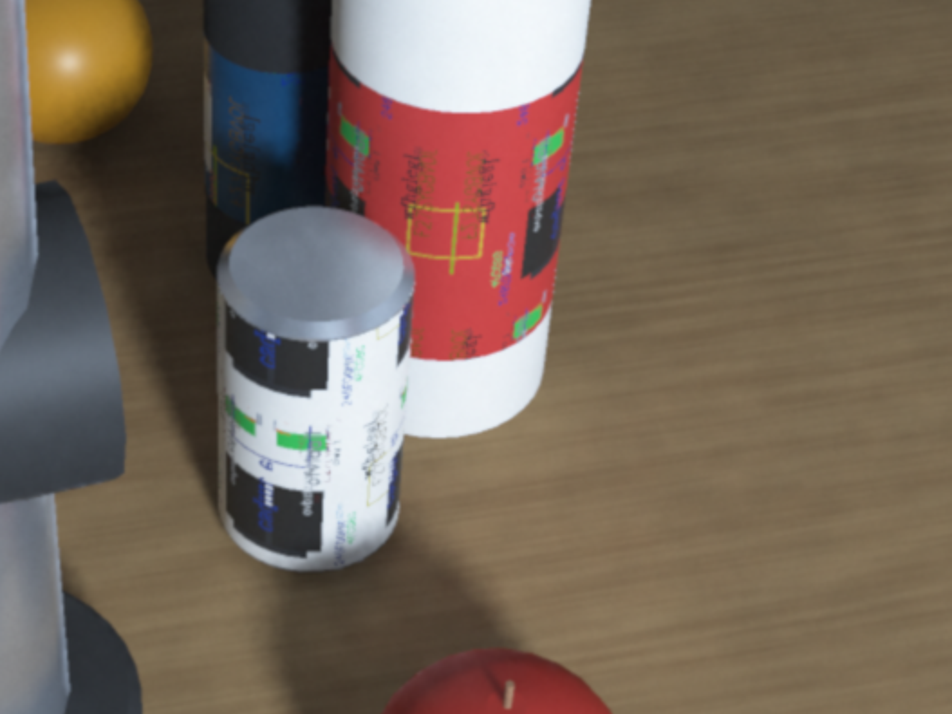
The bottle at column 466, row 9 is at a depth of 75 cm.
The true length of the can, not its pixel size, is 13 cm.
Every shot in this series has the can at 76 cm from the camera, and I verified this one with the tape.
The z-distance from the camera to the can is 76 cm.
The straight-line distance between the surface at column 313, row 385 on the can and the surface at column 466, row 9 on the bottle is 13 cm.
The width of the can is 6 cm.
